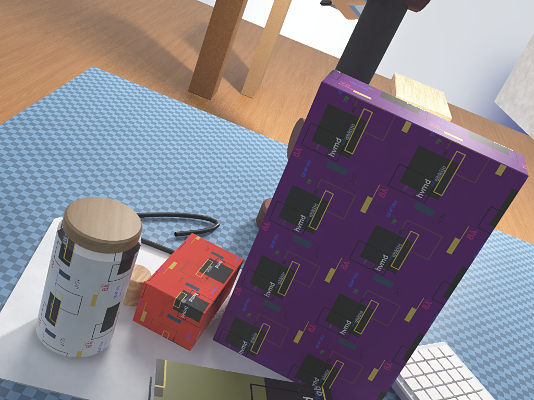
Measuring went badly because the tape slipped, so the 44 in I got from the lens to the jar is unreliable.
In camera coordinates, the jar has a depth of 21.7 in.
